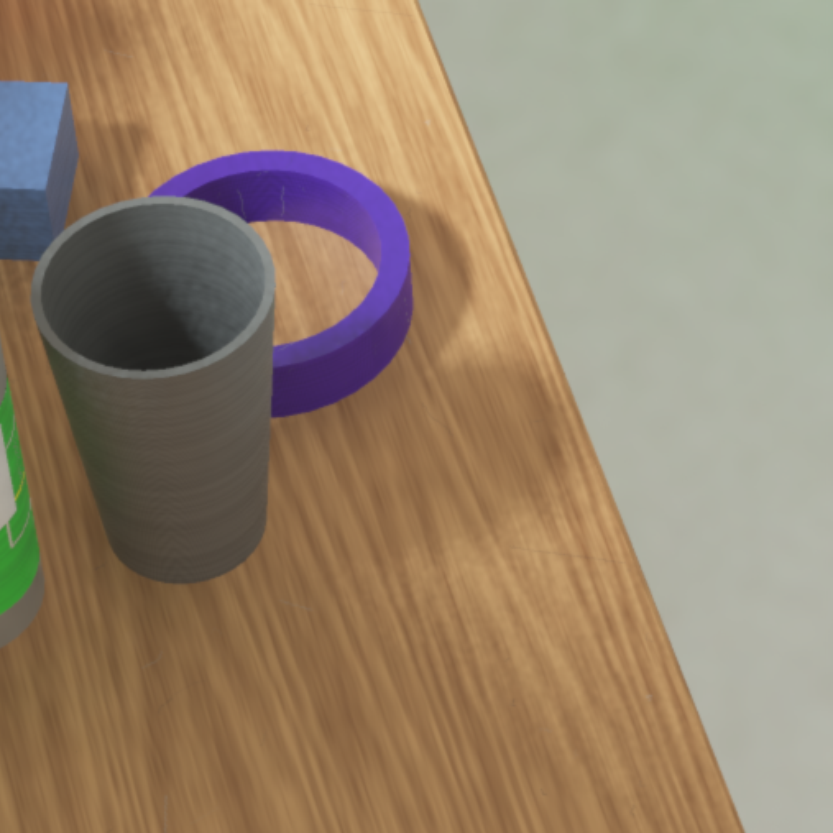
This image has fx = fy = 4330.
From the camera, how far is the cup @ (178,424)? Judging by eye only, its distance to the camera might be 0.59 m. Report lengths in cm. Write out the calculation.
Physical span: about 6.3 cm
Edges: (56, 385), (269, 393)
Apparent span = sqrt((269 - 56)^2 + (393 - 385)^2) = 213 px
Distance from the camera = focal length * physical span / apparent span = 4330 * 6.3 / 213 = 128.1 cm
